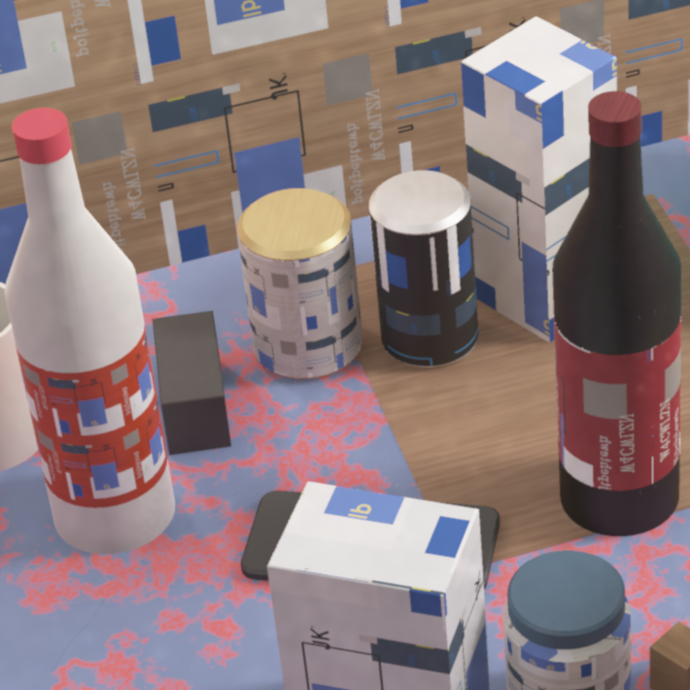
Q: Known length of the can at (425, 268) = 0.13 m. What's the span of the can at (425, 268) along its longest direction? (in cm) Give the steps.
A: Physical size: about 13.0 cm (from the question)
No estimate is needed, so the answer is 13.0 cm.
